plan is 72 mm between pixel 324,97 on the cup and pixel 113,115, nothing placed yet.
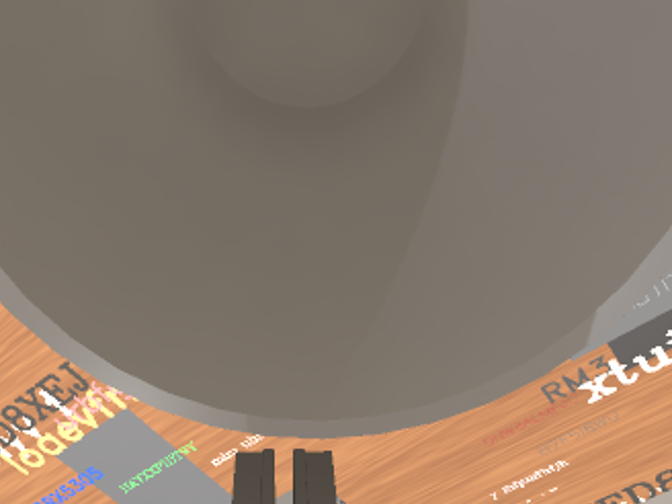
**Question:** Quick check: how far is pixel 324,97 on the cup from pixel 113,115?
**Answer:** Approximately 65 mm.

